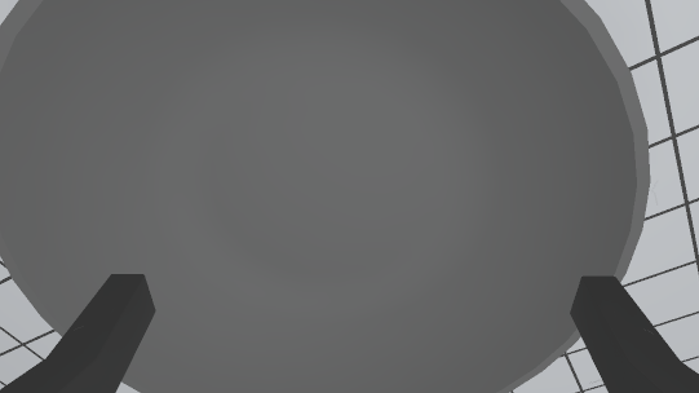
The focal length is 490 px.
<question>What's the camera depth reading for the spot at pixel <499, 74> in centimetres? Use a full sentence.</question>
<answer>The distance between the lens and the spot at pixel <499, 74> is 12.3 cm.</answer>
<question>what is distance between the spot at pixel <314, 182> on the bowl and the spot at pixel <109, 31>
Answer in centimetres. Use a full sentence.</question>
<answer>Measured in 3D, the distance from the spot at pixel <314, 182> on the bowl to the spot at pixel <109, 31> is 6.8 cm.</answer>
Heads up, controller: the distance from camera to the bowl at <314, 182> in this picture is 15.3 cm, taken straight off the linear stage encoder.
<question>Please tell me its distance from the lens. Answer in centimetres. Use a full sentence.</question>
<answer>The distance between the lens and the bowl at <314, 182> is 15.3 cm.</answer>
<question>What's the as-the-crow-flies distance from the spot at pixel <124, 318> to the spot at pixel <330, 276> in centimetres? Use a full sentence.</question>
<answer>Going straight from the spot at pixel <124, 318> to the spot at pixel <330, 276> covers 8.1 cm.</answer>
